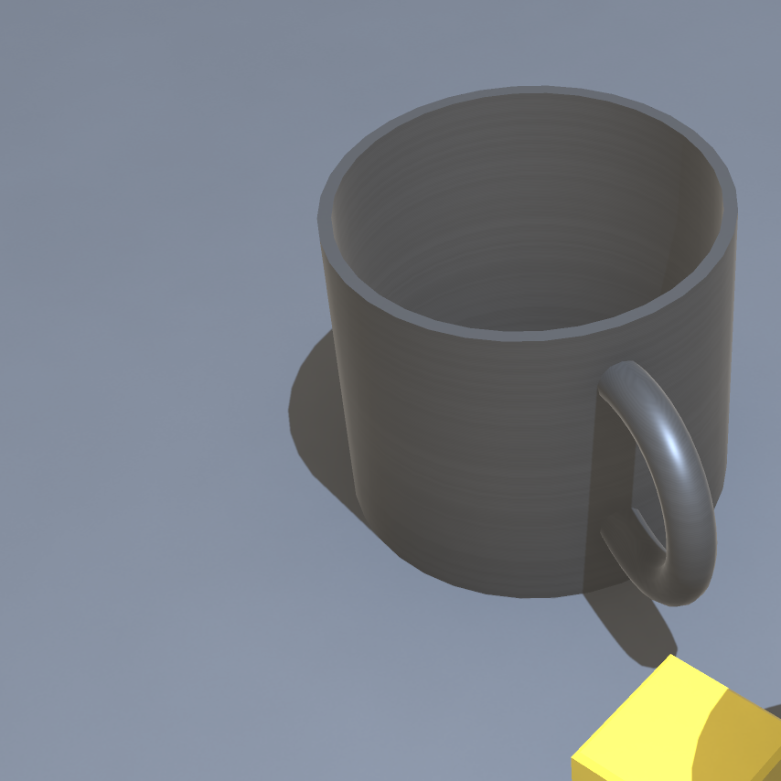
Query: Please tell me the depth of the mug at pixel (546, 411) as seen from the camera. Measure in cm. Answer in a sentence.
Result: The z-distance from the camera to the mug at pixel (546, 411) is 38.7 cm.
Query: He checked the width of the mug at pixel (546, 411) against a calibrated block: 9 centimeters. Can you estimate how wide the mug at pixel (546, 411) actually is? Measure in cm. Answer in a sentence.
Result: Measured across, the mug at pixel (546, 411) comes to 9 cm.
